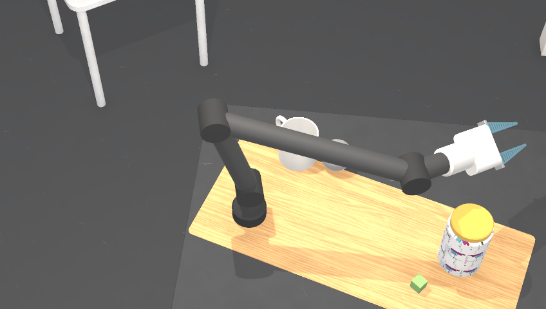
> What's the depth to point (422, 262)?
1.73 metres
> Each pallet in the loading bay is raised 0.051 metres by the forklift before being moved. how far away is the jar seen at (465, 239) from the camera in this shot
1.61 metres
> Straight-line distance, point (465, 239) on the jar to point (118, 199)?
1.37 metres
